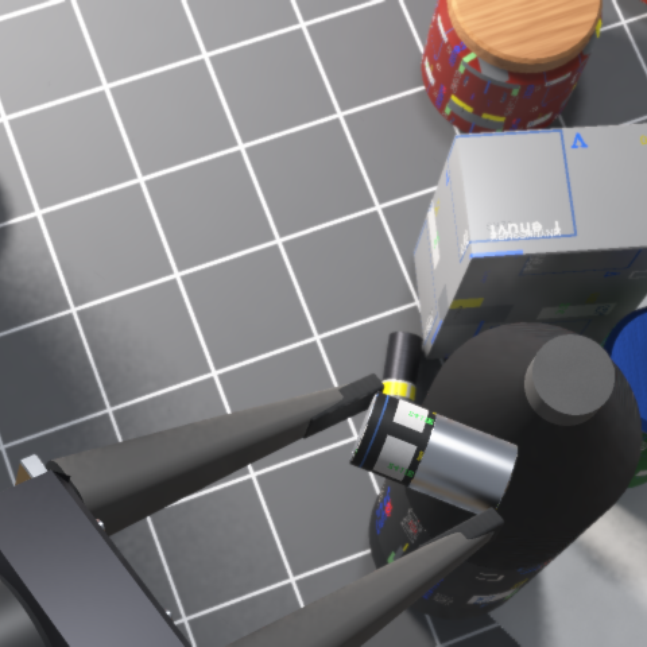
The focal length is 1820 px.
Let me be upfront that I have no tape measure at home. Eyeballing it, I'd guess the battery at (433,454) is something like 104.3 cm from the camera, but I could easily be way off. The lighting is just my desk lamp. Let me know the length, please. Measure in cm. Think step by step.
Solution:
Depth ≈ 58.9 cm
Edge pixels: (361, 426), (506, 483)
Apparent size = sqrt((506 - 361)^2 + (483 - 426)^2) = 156 px
Real size = depth * apparent size / focal length = 58.9 * 156 / 1820 = 5.0 cm
